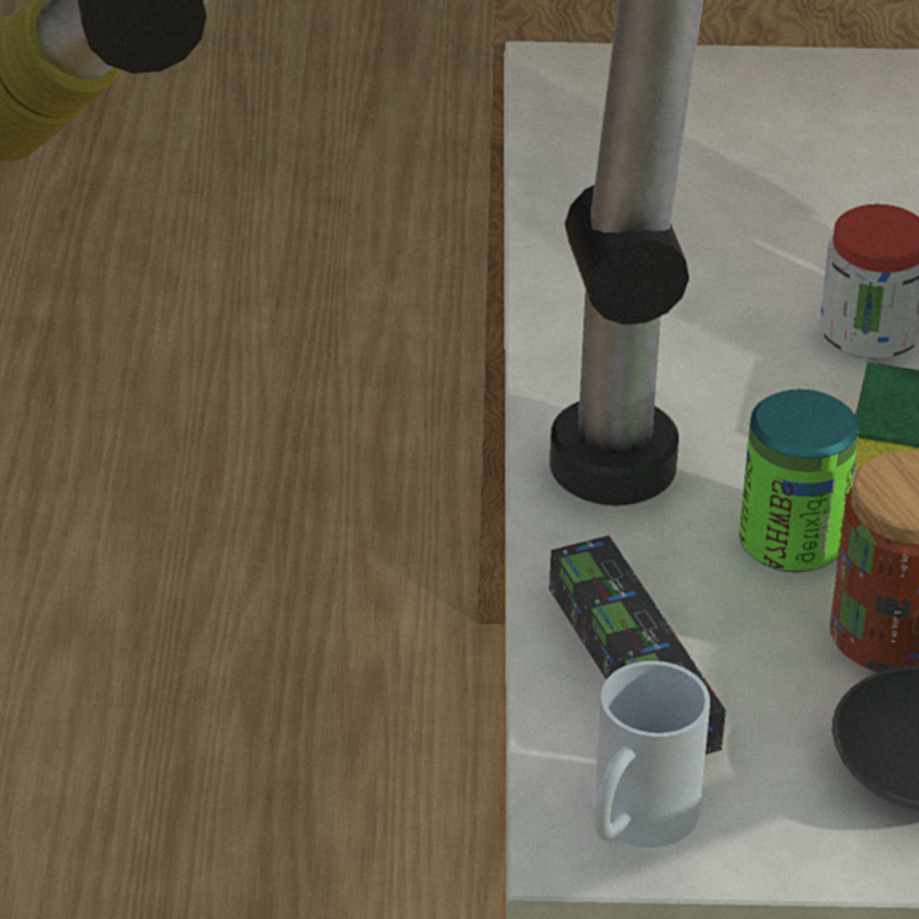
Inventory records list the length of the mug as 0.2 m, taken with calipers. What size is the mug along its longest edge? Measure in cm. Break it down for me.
True size = 20.0 cm, as given
No estimate is needed, so the answer is 20.0 cm.
